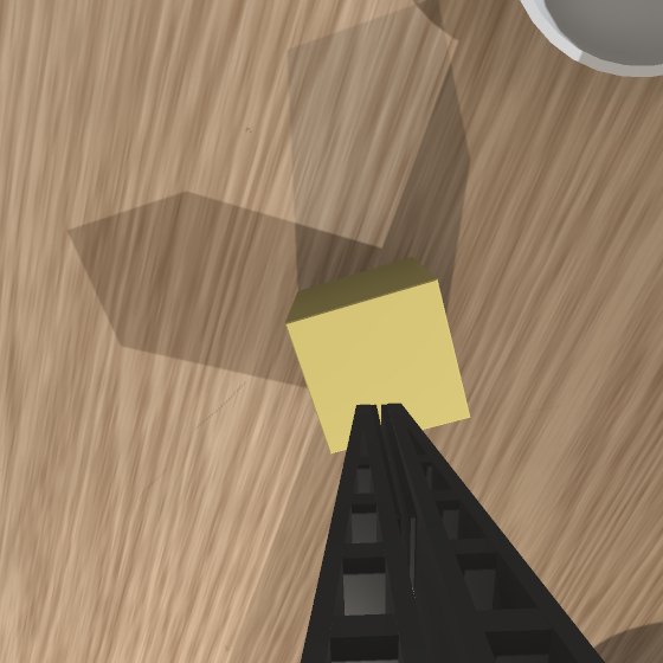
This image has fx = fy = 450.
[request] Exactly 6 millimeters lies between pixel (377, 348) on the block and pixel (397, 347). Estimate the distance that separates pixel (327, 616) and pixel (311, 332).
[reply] about 90 millimeters
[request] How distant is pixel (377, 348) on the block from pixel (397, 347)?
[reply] 6 millimeters
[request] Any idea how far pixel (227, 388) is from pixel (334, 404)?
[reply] about 66 millimeters
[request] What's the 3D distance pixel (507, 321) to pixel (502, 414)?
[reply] about 41 millimeters
